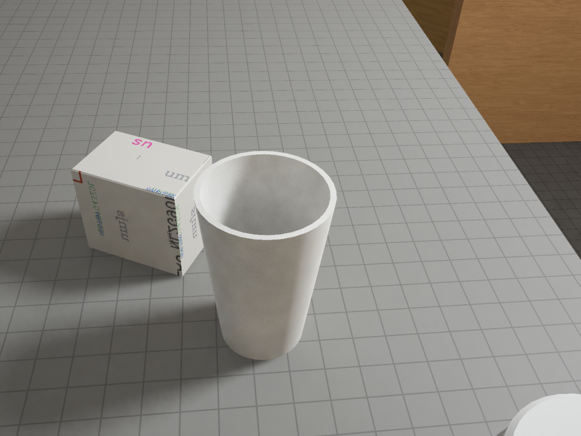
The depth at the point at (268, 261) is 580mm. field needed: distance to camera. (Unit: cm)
It's 58 centimeters.
